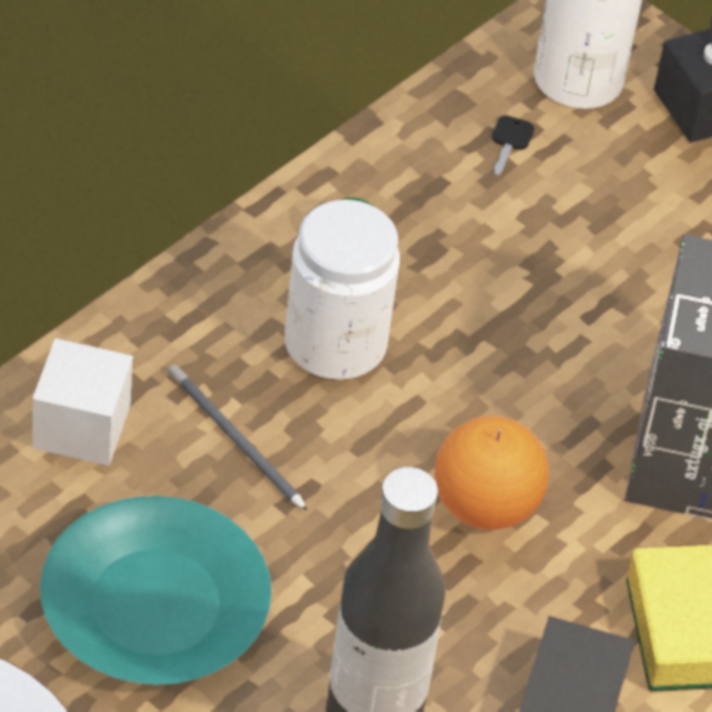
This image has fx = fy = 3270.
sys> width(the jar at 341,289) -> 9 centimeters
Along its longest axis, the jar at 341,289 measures 17 centimeters.
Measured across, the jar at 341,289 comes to 9 centimeters.
